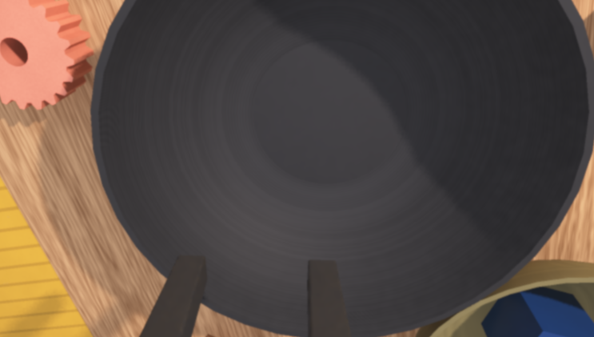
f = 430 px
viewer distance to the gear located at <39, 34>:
181 mm
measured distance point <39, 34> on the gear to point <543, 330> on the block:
274 mm
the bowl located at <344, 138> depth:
214 mm
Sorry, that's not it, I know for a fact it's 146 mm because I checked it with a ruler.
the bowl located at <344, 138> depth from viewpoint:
146 mm
